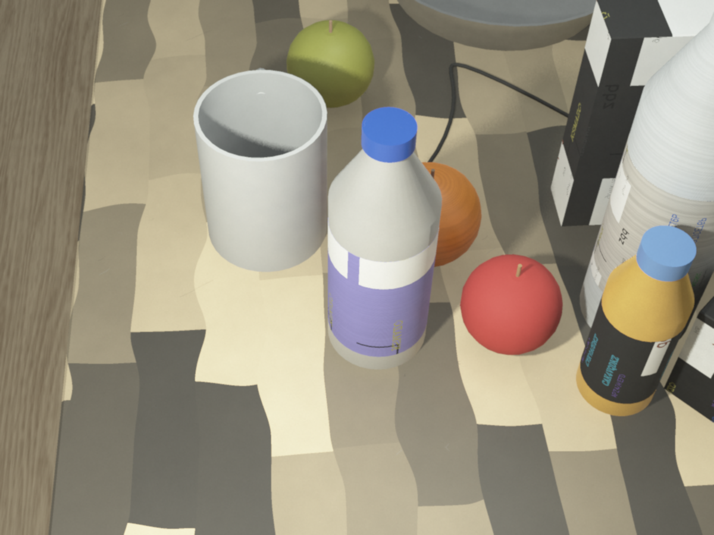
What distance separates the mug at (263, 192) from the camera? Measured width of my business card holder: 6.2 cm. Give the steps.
Physical size ~ 8.3 cm
Edge pixels: (200, 170), (326, 170)
Size in the image = 326 - 200 = 126 px
Focal length ~ 1050 px
Distance = focal length * physical size / size in the image = 1050 * 8.3 / 126 = 69.2 cm
